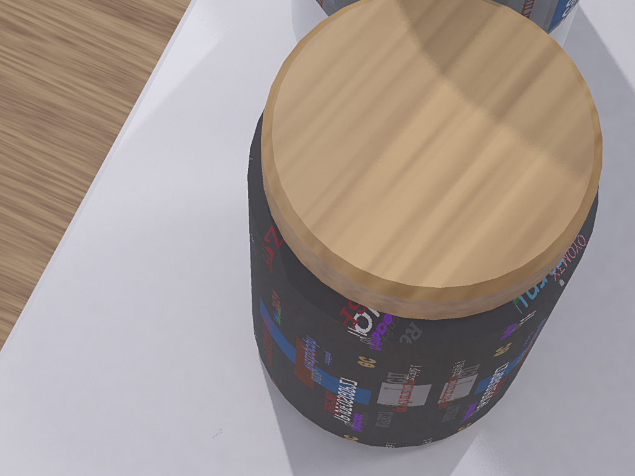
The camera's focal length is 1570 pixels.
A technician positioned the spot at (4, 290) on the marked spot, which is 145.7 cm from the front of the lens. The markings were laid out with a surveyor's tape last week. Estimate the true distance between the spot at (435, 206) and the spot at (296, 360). 9.2 cm.
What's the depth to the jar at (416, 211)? 36.6 cm.
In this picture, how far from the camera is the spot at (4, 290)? 145.7 cm.
